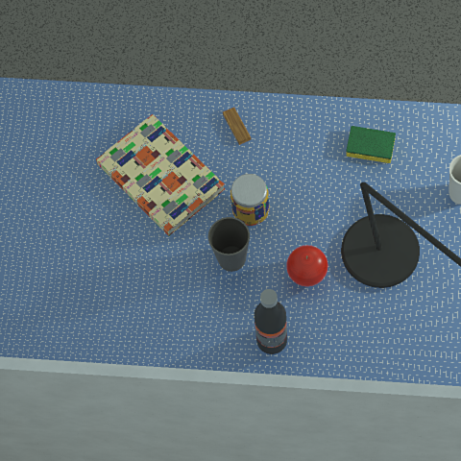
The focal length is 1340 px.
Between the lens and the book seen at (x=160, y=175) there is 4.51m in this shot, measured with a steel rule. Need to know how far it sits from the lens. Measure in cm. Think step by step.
Distance from the camera: about 451.0 cm (as stated)
There's nothing to calculate: the depth is 451.0 cm.
